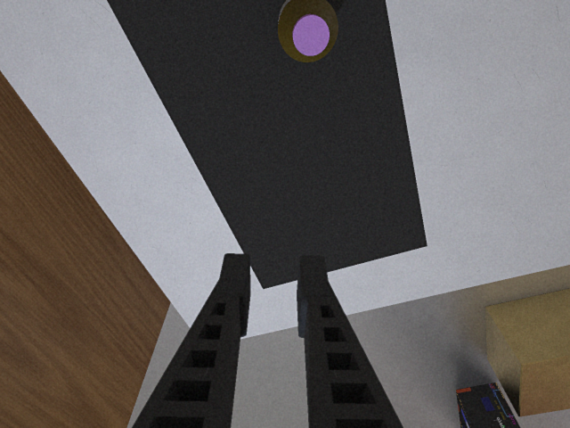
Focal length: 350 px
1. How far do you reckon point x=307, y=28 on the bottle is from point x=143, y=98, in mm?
About 265mm.
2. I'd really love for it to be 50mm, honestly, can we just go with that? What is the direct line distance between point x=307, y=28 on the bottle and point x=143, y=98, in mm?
About 265mm.
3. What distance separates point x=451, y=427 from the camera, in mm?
About 2126mm.
